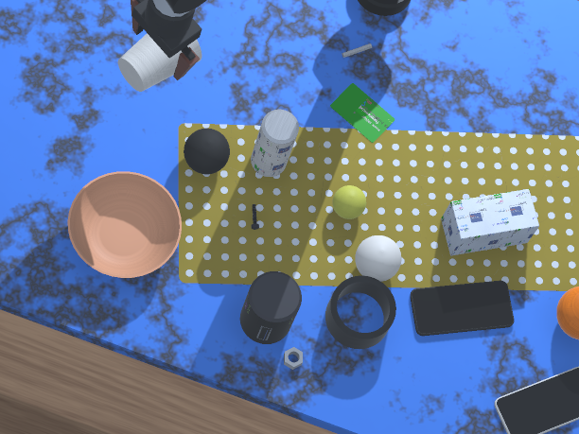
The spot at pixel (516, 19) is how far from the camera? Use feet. Around 10.4 ft
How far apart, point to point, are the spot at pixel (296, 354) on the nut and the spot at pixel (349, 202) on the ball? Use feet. Around 0.8 ft
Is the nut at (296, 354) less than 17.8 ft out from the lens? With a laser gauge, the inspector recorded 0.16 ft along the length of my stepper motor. Yes
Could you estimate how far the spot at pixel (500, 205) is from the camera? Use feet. Around 9.8 ft
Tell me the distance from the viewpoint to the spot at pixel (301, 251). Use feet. Around 9.8 ft
